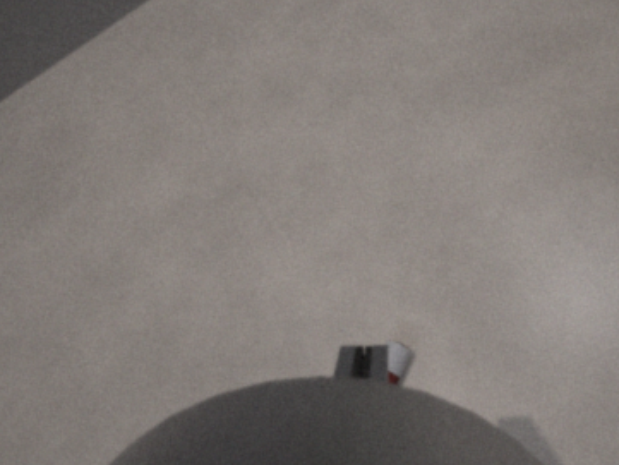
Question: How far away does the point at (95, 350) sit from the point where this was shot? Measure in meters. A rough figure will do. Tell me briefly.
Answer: Depth: 0.36 m.

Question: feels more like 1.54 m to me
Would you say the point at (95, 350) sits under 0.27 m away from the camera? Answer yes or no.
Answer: no

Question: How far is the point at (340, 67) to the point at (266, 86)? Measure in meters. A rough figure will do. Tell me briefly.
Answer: Just about 0.06 m.

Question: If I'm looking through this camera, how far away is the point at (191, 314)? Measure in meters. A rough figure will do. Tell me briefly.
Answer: The point at (191, 314) sits about 0.34 m away.

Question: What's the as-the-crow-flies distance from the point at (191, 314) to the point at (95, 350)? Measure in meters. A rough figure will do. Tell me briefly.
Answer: It's about 0.06 m.

